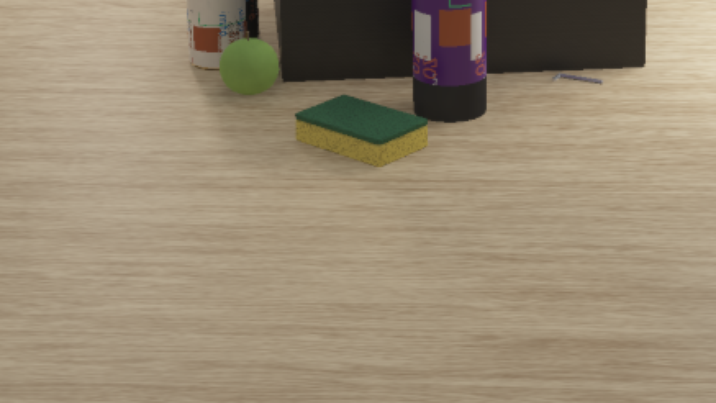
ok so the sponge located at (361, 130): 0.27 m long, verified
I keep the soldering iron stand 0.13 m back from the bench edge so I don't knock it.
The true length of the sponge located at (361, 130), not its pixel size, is 0.27 m.
